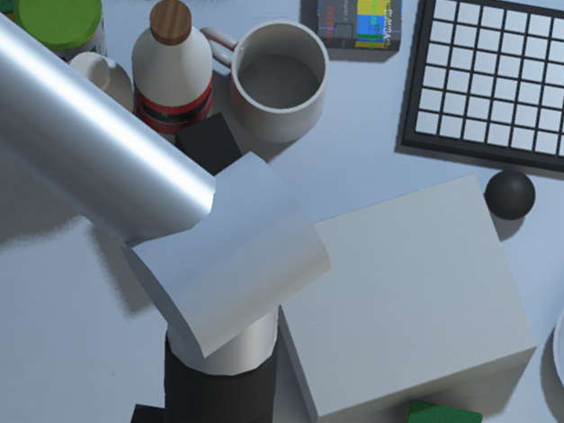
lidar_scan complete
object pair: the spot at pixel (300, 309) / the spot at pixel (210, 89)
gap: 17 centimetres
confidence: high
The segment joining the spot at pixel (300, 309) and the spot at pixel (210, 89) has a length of 17 centimetres.
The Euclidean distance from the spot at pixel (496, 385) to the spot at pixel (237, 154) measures 26 centimetres.
